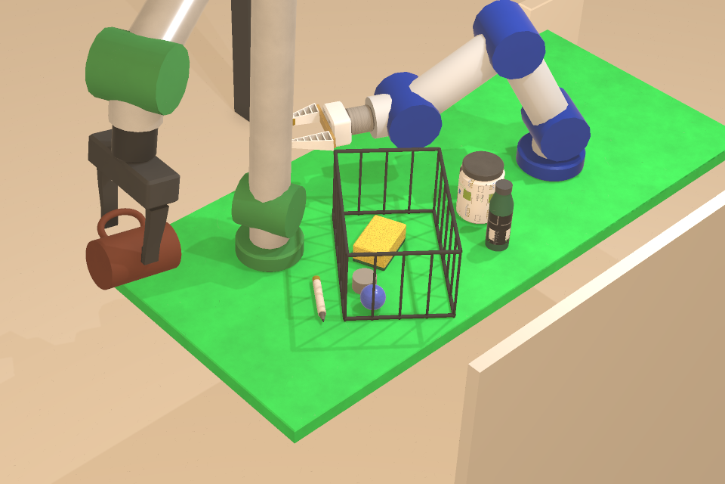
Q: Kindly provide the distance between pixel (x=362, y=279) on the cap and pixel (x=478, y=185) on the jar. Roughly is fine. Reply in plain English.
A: The 3D distance between pixel (x=362, y=279) on the cap and pixel (x=478, y=185) on the jar comes to 0.3 meters.
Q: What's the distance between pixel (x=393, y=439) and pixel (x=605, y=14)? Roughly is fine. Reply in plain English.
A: Straight-line distance, pixel (x=393, y=439) to pixel (x=605, y=14): 2.2 meters.
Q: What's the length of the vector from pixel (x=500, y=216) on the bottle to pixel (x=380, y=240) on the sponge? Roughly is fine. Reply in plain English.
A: In the real scene, pixel (x=500, y=216) on the bottle and pixel (x=380, y=240) on the sponge are separated by 0.2 meters, point to point.
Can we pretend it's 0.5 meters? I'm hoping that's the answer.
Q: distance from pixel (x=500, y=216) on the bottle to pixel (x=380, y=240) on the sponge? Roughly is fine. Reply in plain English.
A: A string stretched from pixel (x=500, y=216) on the bottle to pixel (x=380, y=240) on the sponge would measure 0.2 meters.
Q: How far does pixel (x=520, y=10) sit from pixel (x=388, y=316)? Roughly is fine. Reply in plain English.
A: From pixel (x=388, y=316) to pixel (x=520, y=10) it is 0.6 meters.
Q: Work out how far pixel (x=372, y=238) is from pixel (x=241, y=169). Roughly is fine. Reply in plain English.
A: A straight line from pixel (x=372, y=238) to pixel (x=241, y=169) would be 1.8 meters long.
